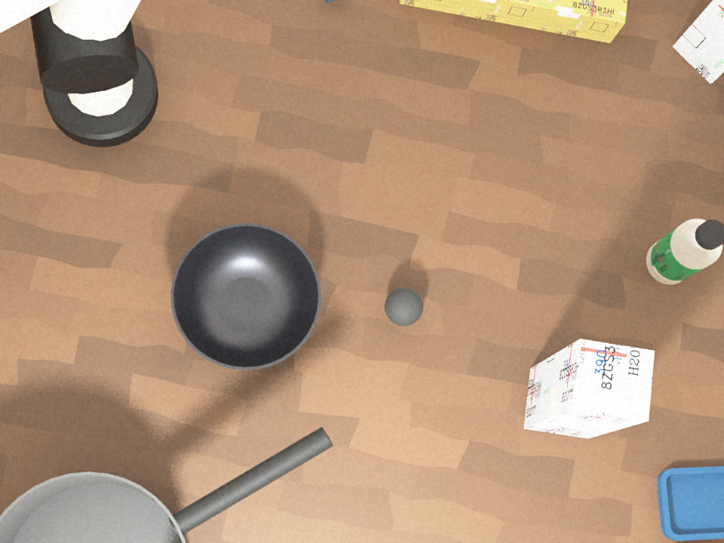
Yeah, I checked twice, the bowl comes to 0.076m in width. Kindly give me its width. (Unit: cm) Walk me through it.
True span = 7.6 cm (your figure)
Answer: 7.6 cm
